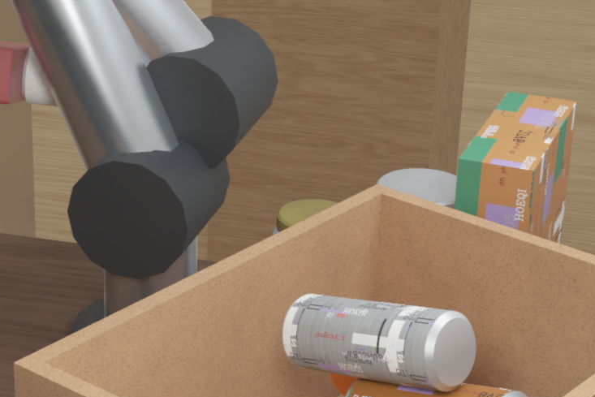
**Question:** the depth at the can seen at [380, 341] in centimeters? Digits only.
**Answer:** 114

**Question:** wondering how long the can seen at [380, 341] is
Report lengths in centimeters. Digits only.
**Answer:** 13.9

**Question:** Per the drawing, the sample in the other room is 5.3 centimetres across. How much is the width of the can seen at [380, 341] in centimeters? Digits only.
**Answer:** 5.1

